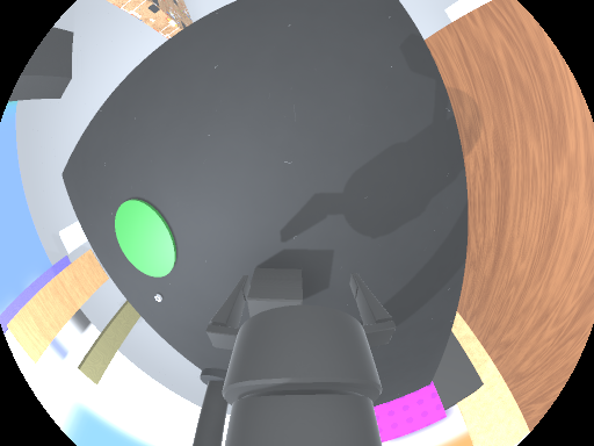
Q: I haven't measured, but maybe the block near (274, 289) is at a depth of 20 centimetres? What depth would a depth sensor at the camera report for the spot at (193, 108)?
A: 13.3 centimetres.
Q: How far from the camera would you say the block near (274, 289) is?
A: 16 centimetres.
